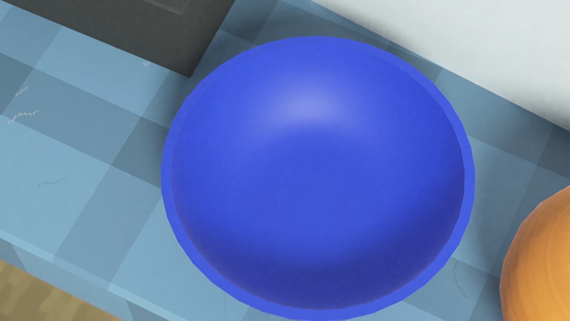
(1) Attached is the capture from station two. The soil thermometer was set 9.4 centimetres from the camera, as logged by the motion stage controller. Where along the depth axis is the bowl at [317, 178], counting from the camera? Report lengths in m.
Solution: 0.339 m
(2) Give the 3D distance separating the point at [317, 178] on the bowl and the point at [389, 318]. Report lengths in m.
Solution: 0.048 m
